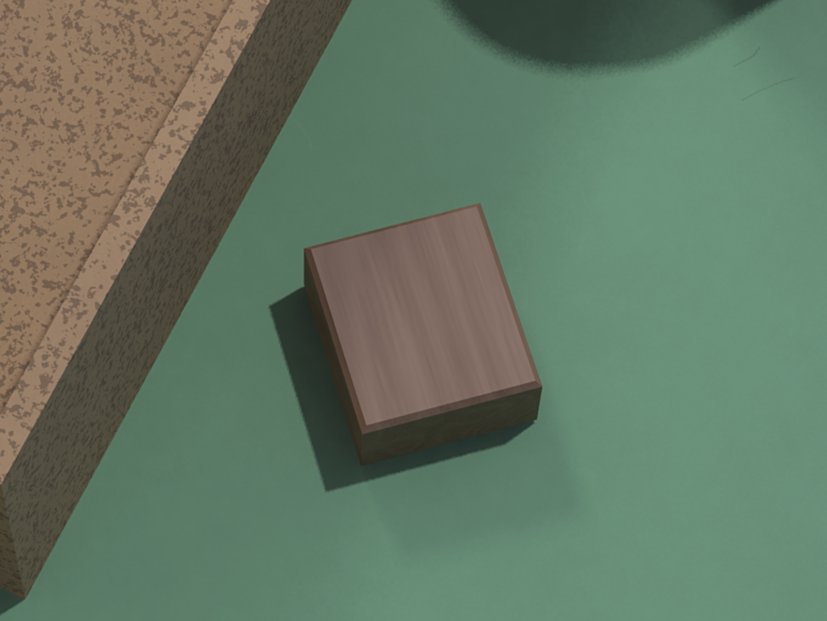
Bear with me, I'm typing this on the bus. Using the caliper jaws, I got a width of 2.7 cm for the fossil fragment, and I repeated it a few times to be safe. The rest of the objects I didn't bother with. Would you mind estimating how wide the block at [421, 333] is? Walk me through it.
Distance ≈ 84.6 cm
Opposite edges: (328, 362), (514, 304)
Apparent size = √((514 − 328)² + (362 − 304)²) = 195 px
Focal length ≈ 3530 px
True size = distance × apparent size / focal length = 84.6 × 195 / 3530 = 4.7 cm
